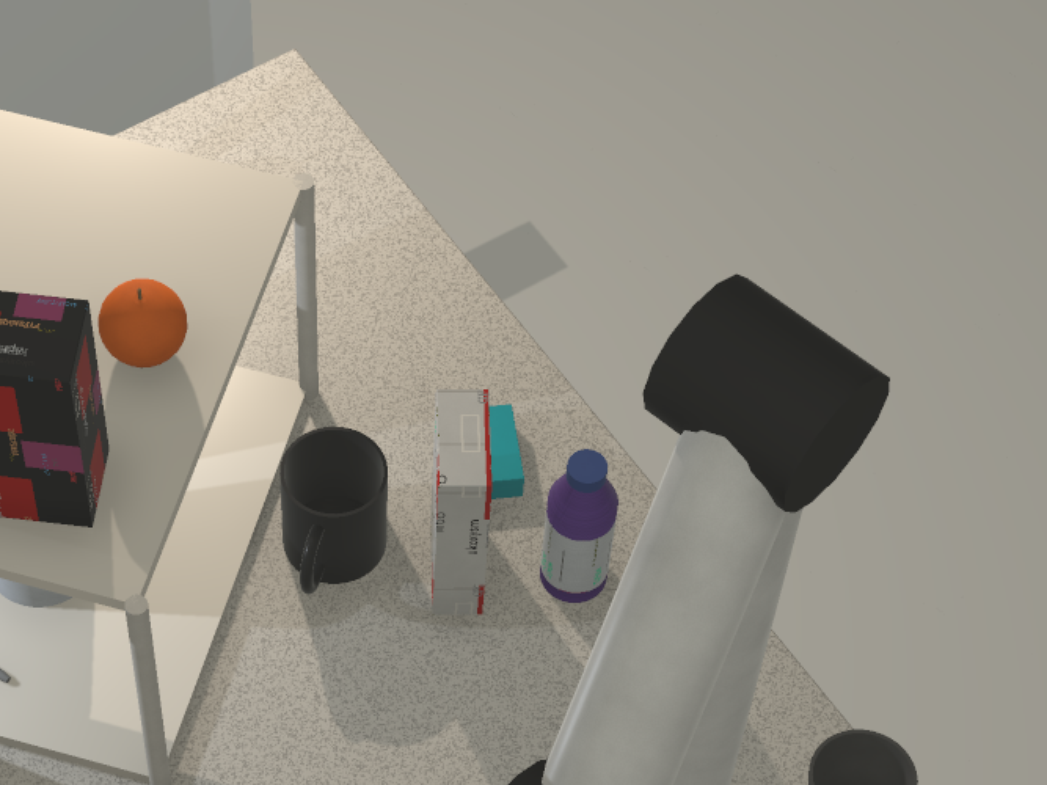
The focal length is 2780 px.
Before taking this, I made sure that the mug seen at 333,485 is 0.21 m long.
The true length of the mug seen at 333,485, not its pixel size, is 0.21 m.
